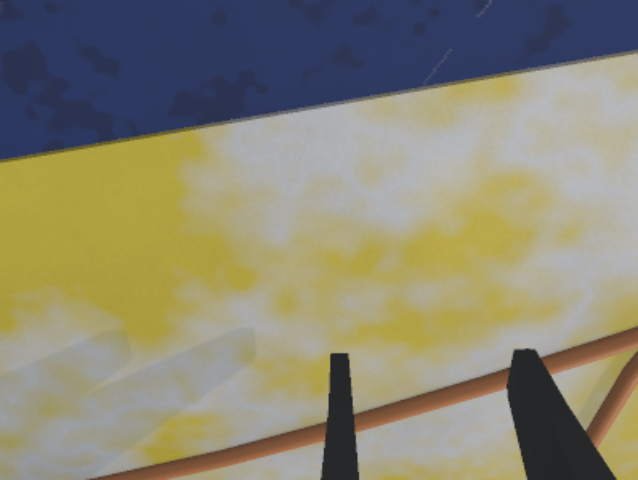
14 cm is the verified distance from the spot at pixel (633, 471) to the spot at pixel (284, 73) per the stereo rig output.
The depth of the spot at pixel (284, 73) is 11 cm.
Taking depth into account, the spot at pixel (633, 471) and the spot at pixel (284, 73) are 14 cm apart.
